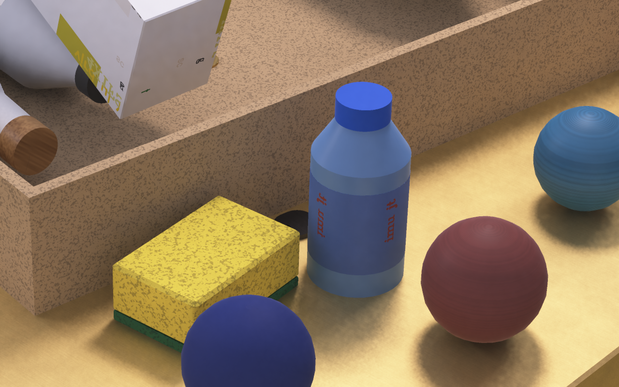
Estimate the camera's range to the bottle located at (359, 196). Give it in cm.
113.3 centimeters
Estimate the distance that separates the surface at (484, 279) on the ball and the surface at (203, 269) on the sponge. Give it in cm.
14.8 centimeters
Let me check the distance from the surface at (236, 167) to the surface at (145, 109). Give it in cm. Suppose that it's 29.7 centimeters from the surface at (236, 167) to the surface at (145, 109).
29.7 centimeters
